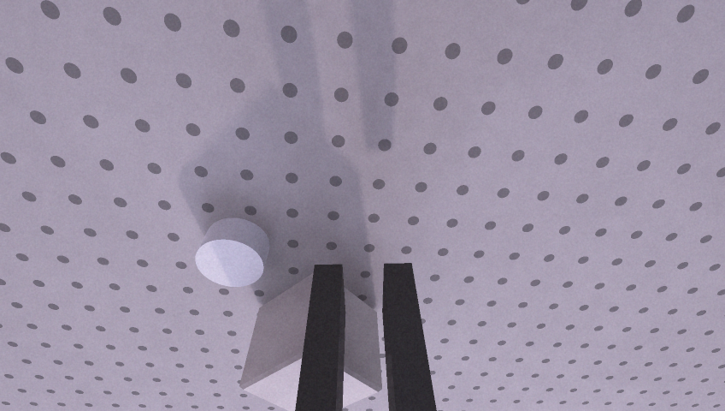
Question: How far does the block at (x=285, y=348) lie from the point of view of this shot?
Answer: 12.6 cm.

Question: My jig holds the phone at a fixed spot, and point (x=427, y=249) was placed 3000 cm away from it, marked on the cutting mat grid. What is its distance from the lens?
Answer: That 3000 cm doesn't fit this picture. I'd estimate 14.3 cm.

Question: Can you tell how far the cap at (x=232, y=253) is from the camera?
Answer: 12.5 cm.

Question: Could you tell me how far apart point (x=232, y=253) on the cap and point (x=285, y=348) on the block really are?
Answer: 3.9 cm.

